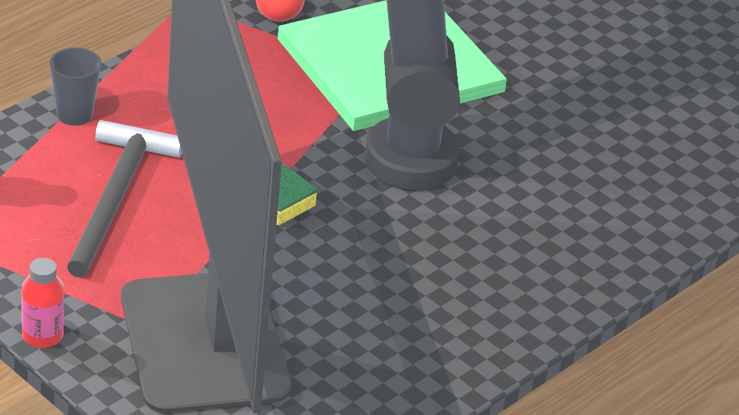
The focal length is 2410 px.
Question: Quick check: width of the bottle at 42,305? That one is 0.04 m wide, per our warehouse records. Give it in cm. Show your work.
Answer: Physical size = 4.0 cm (from the question)
Answer: 4.0 cm
